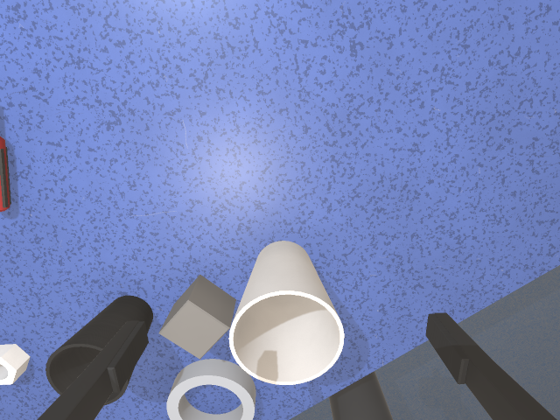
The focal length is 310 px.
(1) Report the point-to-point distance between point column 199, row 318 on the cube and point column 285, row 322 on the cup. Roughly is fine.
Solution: 8 cm
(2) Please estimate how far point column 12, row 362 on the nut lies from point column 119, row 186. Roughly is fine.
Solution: 24 cm
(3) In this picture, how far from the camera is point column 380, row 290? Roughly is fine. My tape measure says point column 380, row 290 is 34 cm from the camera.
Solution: 34 cm
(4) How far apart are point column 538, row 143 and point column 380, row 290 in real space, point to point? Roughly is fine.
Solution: 21 cm
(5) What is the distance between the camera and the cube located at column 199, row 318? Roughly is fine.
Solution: 29 cm
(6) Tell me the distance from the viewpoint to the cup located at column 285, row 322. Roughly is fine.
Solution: 29 cm
